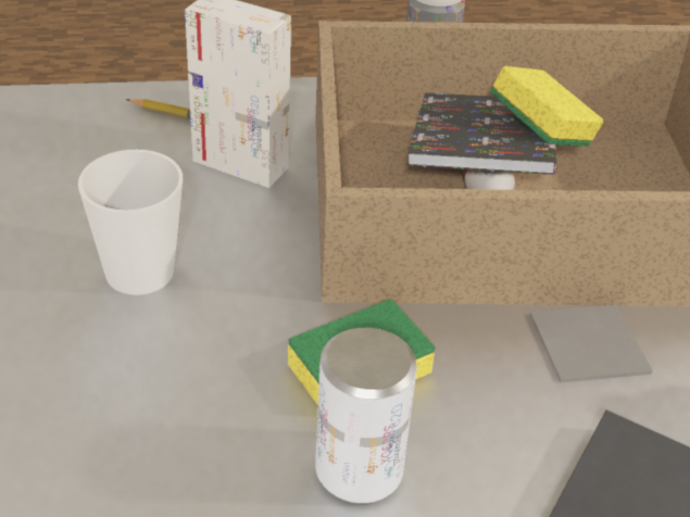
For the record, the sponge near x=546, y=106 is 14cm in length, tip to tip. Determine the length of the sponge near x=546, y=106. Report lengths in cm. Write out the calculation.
Real span: about 14.0 cm (from the question)
There's nothing to calculate: the length is 14.0 cm.
